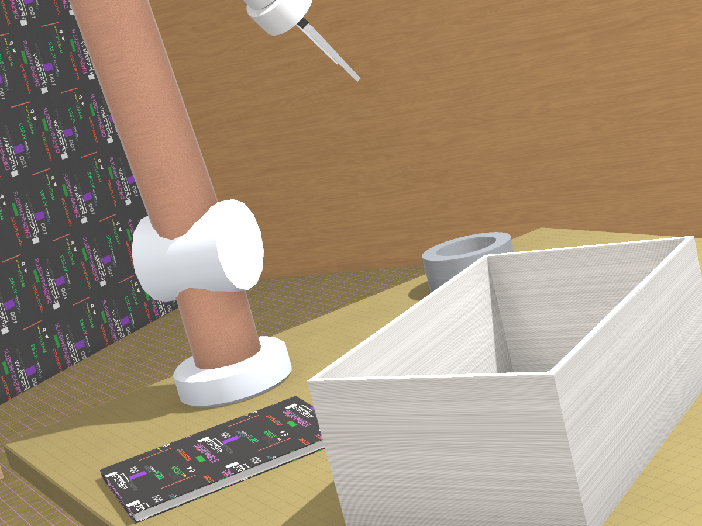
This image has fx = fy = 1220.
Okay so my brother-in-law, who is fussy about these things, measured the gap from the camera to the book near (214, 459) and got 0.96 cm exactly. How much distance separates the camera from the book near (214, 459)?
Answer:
About 111.2 cm, going by the photo. Is 0.96 cm a typo?
